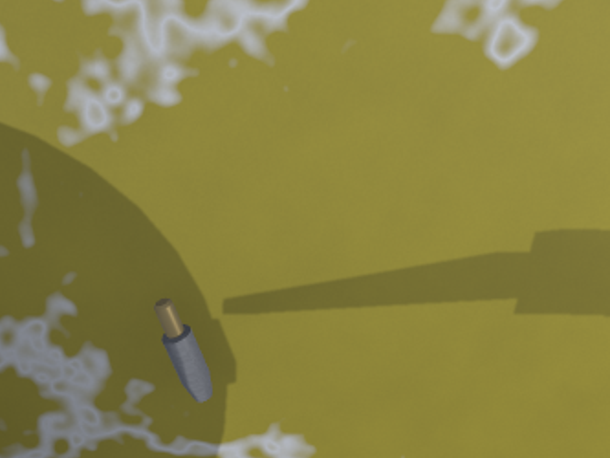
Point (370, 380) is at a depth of 19 centimeters.
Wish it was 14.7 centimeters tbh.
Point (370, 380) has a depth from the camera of 19 centimeters.
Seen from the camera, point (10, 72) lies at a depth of 13.7 centimeters.
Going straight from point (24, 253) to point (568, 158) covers 14.7 centimeters.
